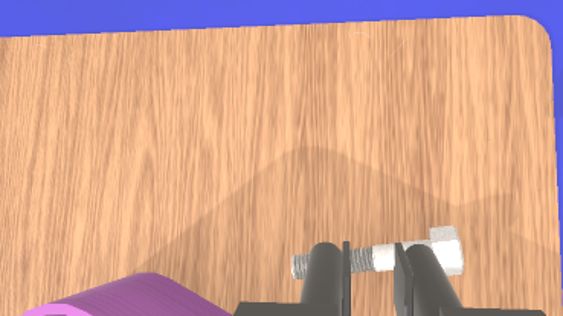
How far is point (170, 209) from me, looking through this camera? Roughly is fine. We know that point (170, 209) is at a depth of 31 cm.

Using the given value, 31 cm.

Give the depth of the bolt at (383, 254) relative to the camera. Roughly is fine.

25 cm from the camera.

